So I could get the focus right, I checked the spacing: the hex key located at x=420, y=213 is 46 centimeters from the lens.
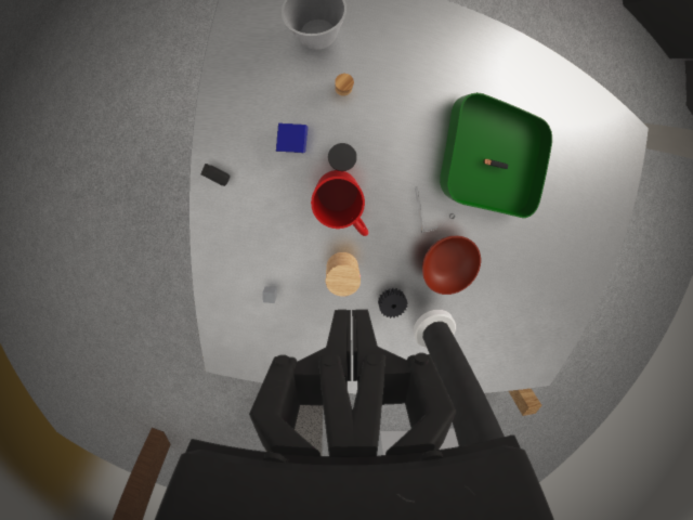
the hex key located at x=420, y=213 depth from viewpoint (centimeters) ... 46
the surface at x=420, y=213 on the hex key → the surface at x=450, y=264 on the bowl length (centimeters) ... 12
